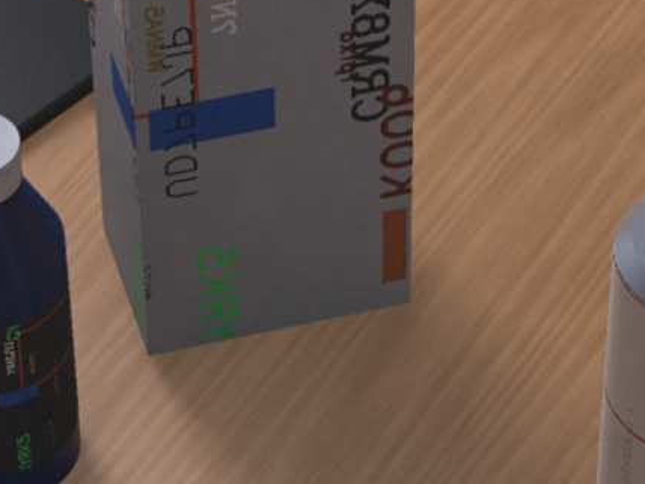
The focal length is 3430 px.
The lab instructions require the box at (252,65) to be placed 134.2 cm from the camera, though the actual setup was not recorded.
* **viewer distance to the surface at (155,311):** 111.2 cm
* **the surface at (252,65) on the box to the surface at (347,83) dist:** 3.4 cm
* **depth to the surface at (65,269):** 104 cm
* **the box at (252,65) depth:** 105.4 cm
